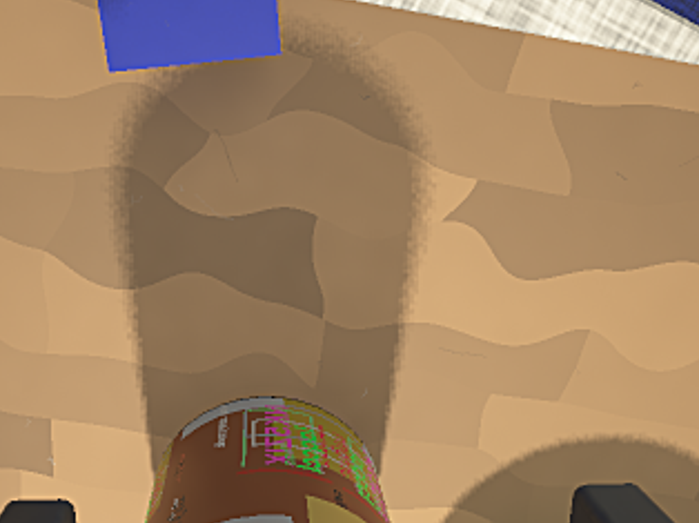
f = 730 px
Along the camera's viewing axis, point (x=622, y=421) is 25 centimetres out.
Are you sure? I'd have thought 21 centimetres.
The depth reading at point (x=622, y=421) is 25 centimetres.
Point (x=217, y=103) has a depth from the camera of 20 centimetres.
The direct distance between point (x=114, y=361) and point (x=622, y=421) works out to 17 centimetres.
